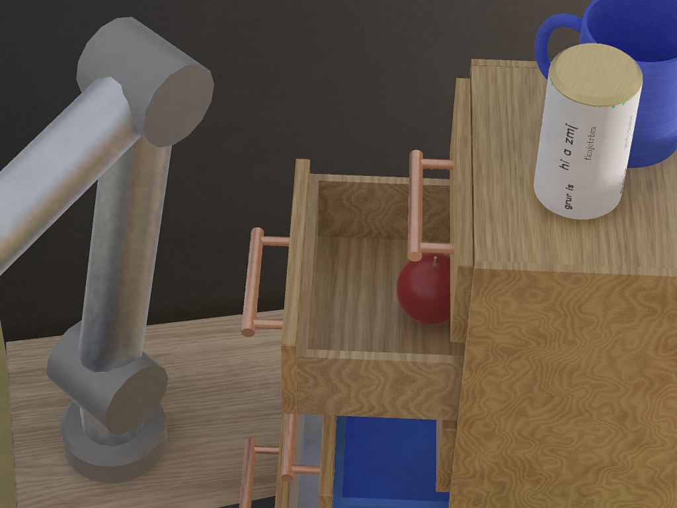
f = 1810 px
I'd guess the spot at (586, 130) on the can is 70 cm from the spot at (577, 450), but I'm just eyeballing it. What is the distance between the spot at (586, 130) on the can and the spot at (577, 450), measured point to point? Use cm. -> 31 cm
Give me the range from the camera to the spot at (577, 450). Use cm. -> 146 cm
